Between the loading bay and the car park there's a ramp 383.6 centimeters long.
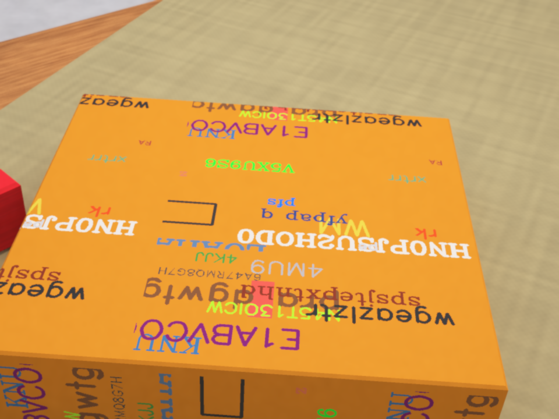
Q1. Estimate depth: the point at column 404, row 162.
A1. 29.6 centimeters.

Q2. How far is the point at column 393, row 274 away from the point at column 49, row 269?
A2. 10.3 centimeters.

